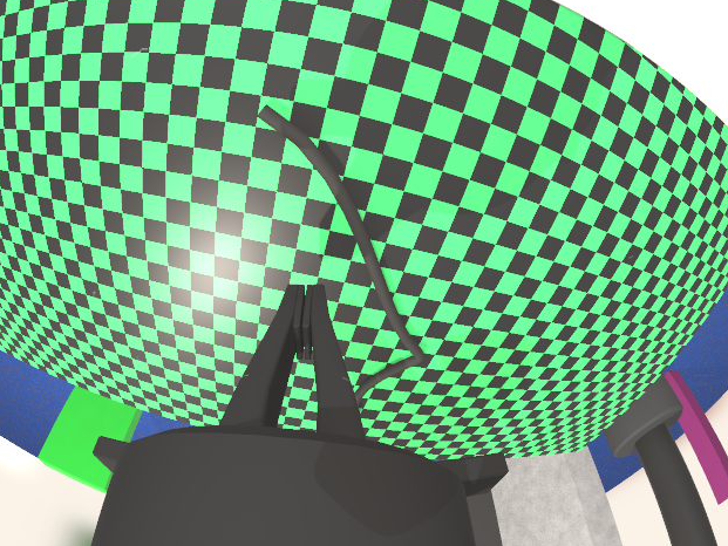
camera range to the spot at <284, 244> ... 13.2 cm
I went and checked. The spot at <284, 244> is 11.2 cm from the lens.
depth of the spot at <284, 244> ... 11.2 cm
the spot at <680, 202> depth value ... 10.5 cm
